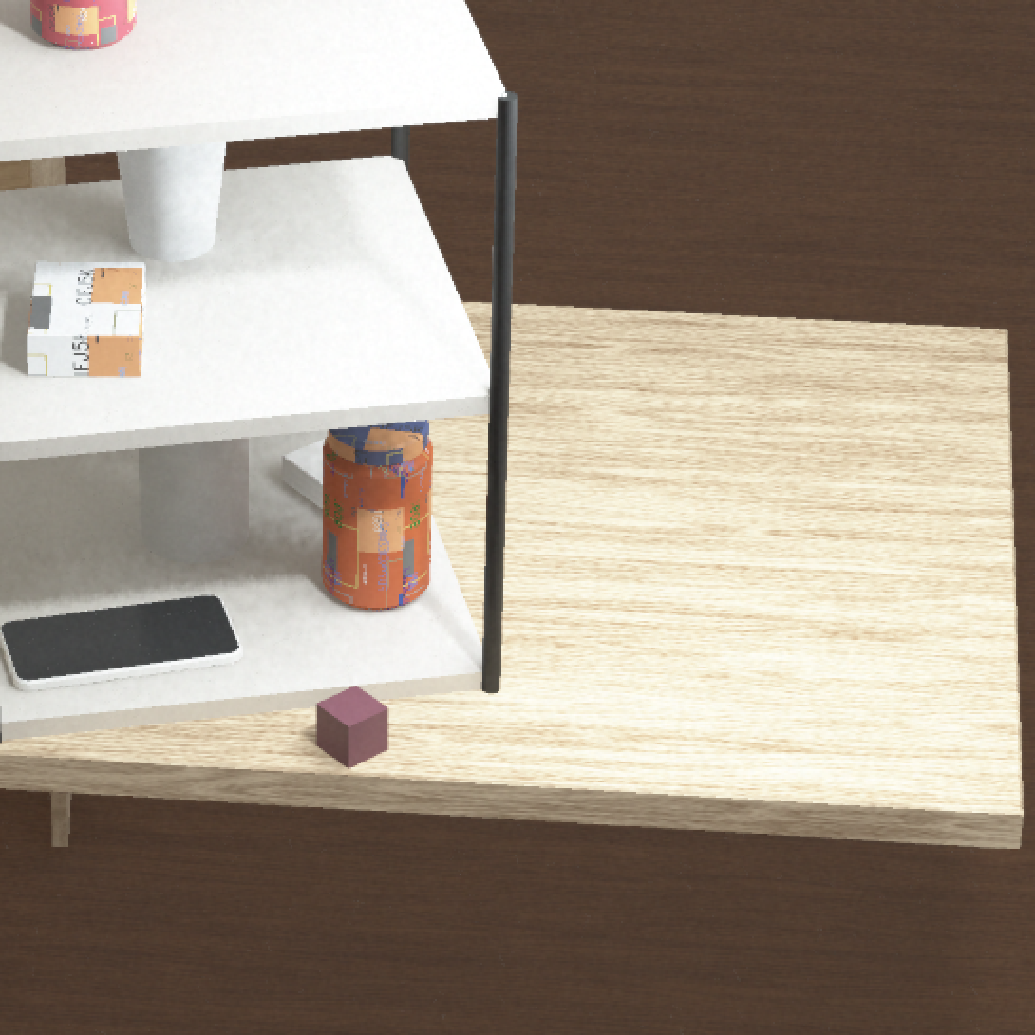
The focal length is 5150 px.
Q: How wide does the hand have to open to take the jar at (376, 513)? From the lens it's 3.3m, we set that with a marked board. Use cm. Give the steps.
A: Distance = 330.0 cm (from the question)
Endpoints: (323, 514), (430, 514)
Size in pixels = 430 - 323 = 107 px
True size = distance * size in pixels / focal length = 330.0 * 107 / 5150 = 6.9 cm
